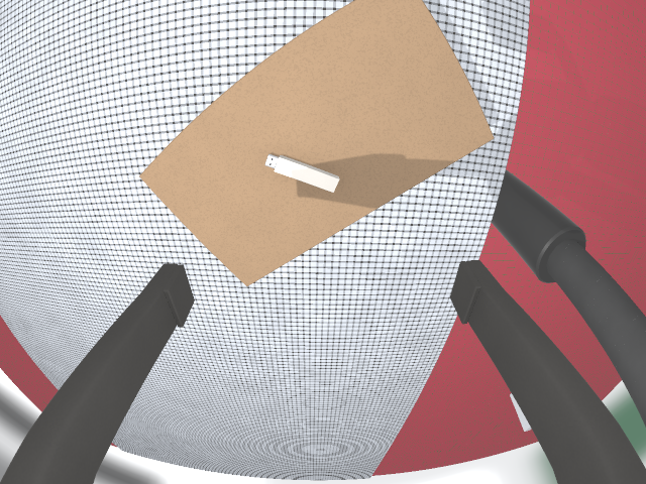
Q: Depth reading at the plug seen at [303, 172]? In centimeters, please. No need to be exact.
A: 20
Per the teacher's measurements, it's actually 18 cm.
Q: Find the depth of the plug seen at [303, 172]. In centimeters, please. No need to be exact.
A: 18
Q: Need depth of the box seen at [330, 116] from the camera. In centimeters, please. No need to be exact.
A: 17
